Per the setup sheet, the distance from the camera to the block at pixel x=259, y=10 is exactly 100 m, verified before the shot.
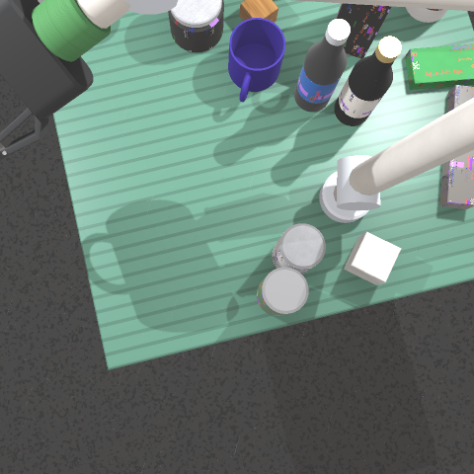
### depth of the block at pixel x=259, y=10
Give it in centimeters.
Roughly 103.3 cm. The 100 m figure must have the wrong number or unit.

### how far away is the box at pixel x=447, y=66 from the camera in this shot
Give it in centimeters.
103.4 cm

